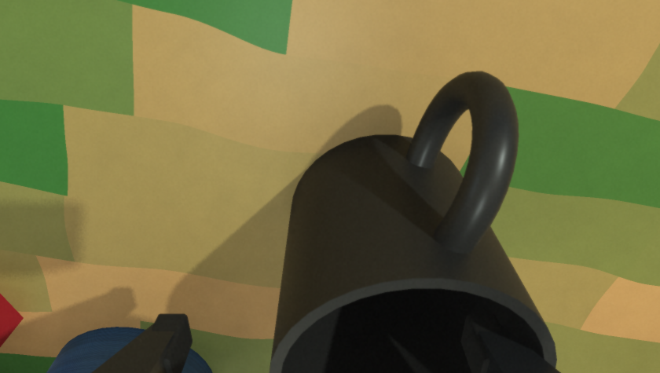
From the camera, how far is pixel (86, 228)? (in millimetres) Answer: 179 millimeters.
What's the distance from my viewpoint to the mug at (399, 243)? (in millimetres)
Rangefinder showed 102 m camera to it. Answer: 102 m can't be right. It looks like about 102 millimeters.
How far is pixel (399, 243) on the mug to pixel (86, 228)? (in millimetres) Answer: 143 millimeters.
